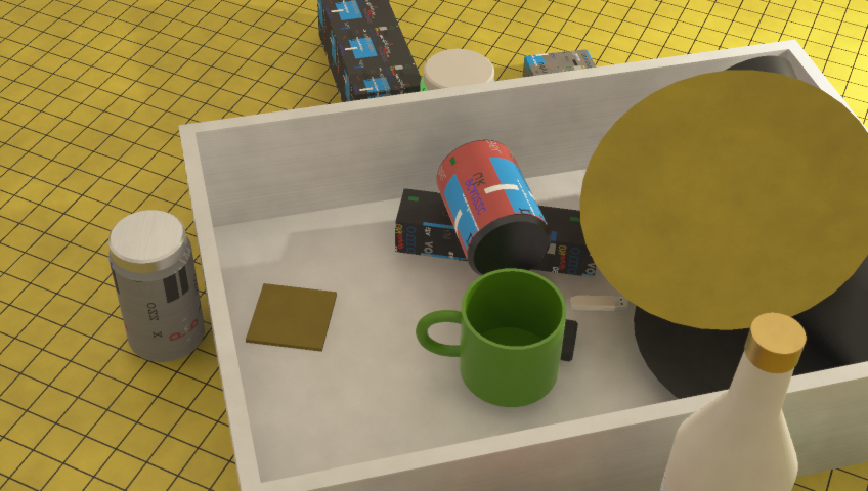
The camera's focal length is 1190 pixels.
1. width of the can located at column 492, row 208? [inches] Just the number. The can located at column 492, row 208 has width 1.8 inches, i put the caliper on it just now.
1.8
